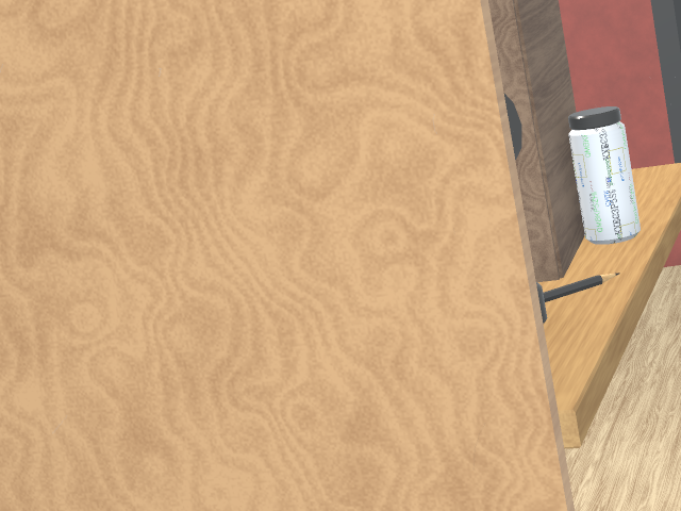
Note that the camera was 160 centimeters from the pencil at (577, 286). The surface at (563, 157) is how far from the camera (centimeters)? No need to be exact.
About 180 centimeters
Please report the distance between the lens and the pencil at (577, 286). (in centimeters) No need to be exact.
160 centimeters
